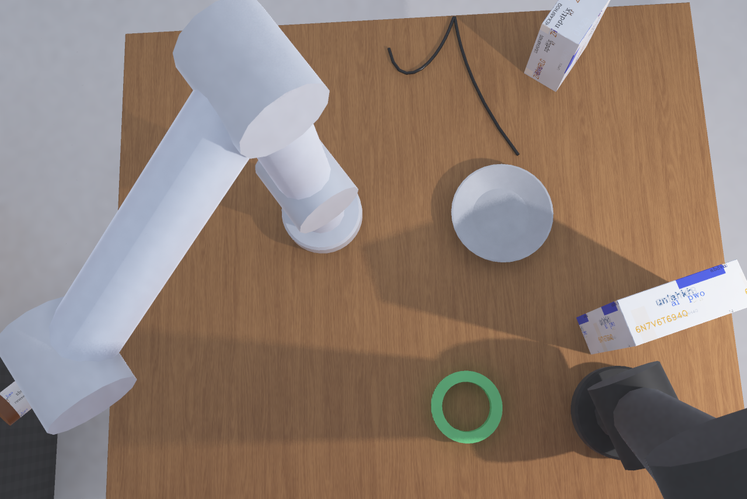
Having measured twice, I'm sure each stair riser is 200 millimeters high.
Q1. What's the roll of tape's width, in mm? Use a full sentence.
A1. The span of the roll of tape from edge to edge is 109 millimeters.

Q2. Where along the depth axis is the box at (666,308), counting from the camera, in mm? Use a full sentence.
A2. Along the camera's viewing axis, the box at (666,308) is 888 millimeters out.

